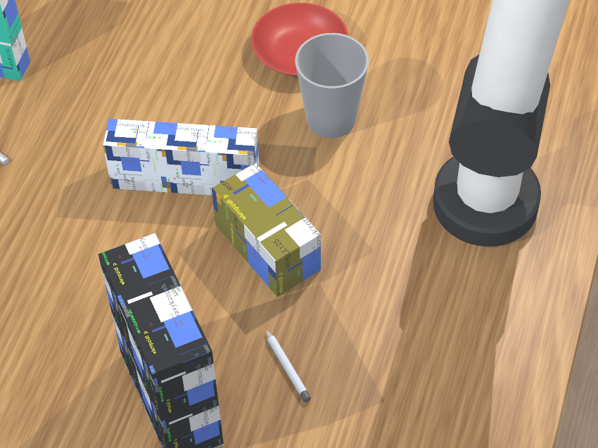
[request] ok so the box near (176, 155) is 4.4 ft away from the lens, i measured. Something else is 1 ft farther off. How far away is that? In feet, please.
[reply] 5.4 ft
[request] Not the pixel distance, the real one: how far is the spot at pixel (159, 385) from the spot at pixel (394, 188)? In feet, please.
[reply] ~1.3 ft
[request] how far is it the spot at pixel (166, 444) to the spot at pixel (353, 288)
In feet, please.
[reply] ~0.8 ft
